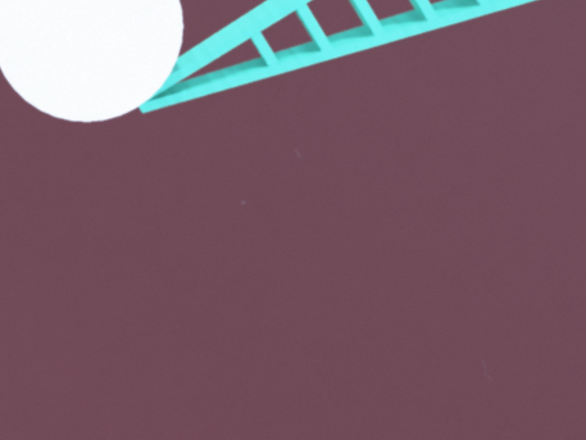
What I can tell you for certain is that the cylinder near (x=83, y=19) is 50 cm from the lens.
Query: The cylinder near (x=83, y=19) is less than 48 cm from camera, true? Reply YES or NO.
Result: NO
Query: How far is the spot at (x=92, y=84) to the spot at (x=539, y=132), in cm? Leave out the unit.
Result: 99
